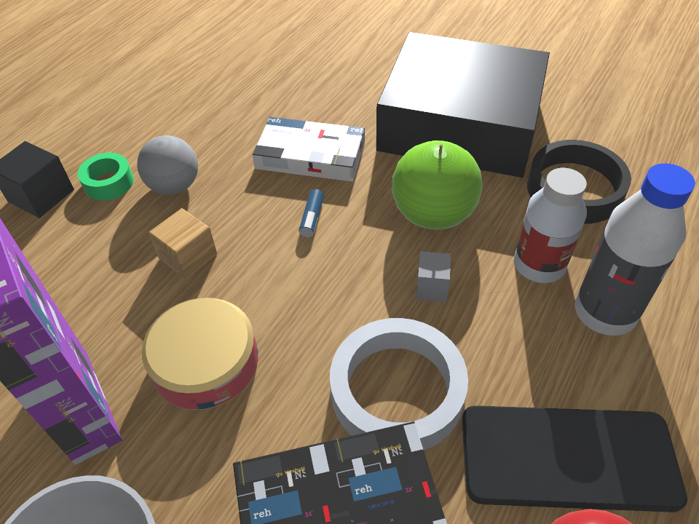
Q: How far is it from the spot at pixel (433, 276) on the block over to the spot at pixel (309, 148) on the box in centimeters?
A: 20.5 cm.
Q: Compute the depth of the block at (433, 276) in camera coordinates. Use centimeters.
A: 53 cm.
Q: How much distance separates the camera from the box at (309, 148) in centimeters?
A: 65 cm.
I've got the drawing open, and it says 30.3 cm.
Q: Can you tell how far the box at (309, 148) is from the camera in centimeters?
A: 30.3 cm.
